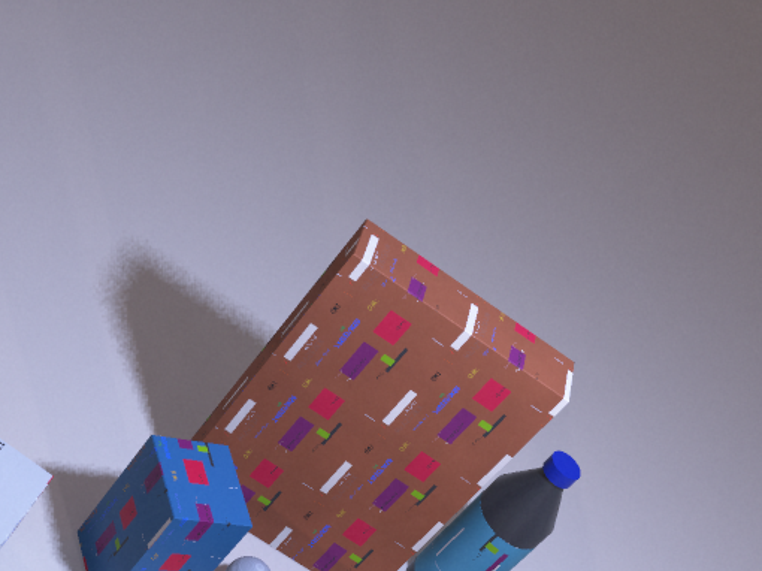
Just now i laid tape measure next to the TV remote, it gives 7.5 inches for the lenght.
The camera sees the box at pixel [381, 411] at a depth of 45.8 inches.
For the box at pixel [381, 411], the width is 8 inches.
